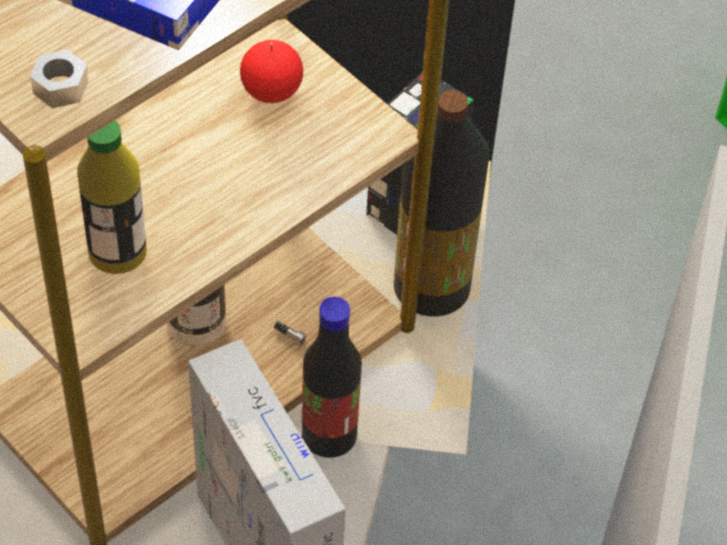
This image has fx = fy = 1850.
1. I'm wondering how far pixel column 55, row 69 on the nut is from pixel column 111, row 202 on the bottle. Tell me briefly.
Close to 0.7 feet.
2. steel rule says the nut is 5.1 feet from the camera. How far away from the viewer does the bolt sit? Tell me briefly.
Depth: 7.2 feet.
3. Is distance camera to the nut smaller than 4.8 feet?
no
